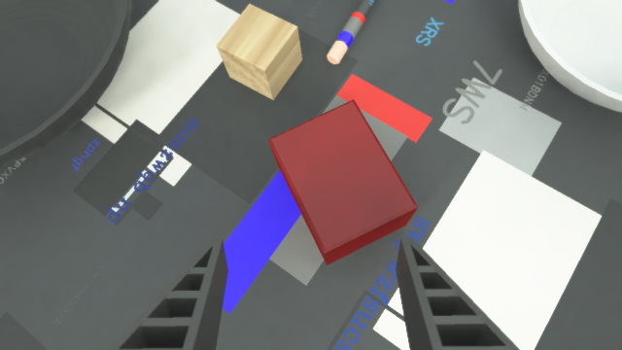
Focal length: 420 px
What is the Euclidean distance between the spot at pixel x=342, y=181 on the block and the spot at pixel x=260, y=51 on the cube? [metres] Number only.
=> 0.085
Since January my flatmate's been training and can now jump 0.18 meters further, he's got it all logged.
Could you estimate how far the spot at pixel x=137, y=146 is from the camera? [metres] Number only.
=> 0.242
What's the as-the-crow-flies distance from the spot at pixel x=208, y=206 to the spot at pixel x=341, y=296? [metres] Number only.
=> 0.084
